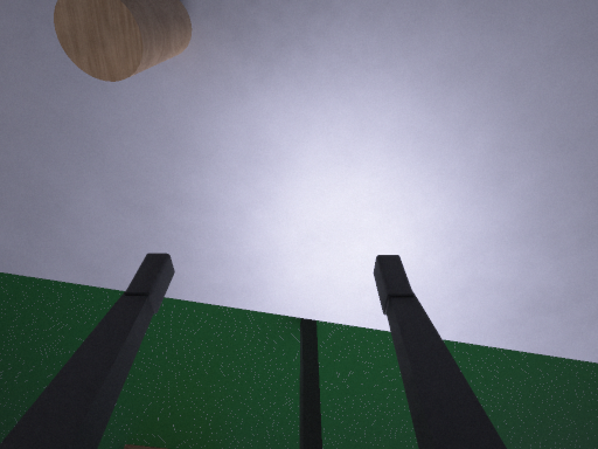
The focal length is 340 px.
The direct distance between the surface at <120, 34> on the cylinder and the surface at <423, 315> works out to 160 mm.
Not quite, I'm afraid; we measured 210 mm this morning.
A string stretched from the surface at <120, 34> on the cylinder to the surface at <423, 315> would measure 210 mm.
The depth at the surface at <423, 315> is 140 mm.
